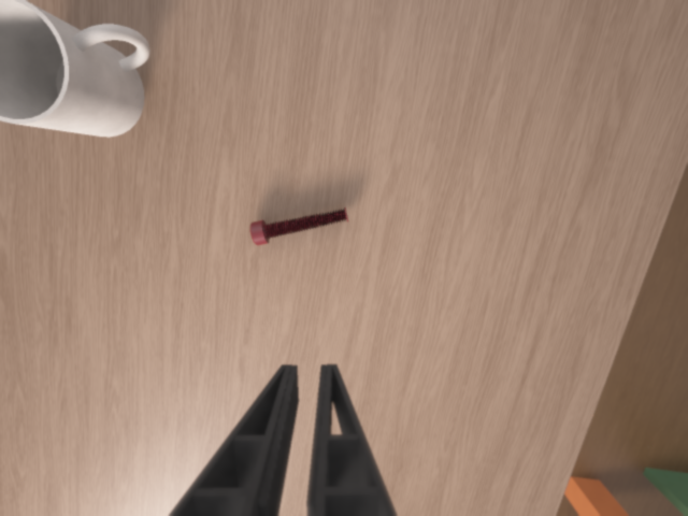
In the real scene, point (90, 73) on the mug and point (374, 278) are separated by 30 centimetres, point to point.
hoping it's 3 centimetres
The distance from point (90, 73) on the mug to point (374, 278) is 30 centimetres.
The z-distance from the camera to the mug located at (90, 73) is 27 centimetres.
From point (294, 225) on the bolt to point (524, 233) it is 24 centimetres.
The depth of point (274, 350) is 41 centimetres.
